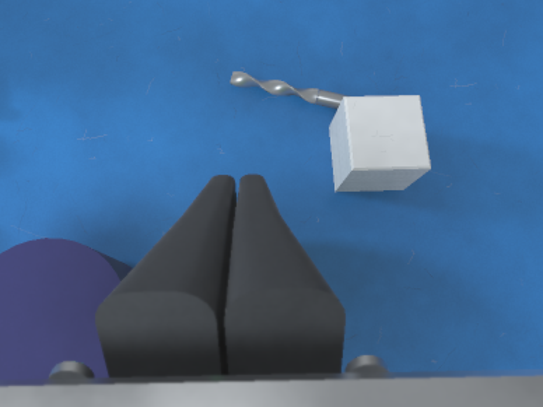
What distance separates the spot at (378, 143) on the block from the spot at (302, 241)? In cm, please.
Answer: Looks like 5.6 centimeters.
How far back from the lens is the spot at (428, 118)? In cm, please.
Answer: 23.8 centimeters.
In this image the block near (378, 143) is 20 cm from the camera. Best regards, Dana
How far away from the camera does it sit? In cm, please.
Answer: I'll go with the given 20 centimeters.
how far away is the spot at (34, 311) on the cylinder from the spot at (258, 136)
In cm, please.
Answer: Straight line: 12.5 centimeters.
